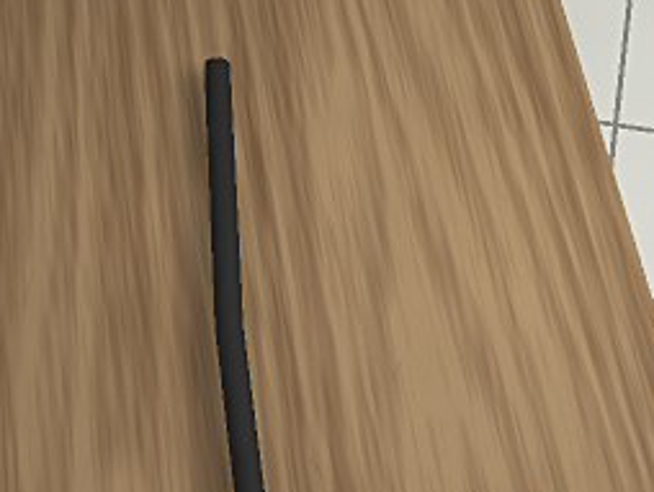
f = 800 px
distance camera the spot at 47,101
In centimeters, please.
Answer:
Approximately 19.8 cm.
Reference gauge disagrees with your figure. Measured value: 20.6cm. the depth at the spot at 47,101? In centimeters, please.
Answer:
It's 20.6 cm away.
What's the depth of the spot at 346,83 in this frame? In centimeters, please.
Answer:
Depth: 20.3 cm.
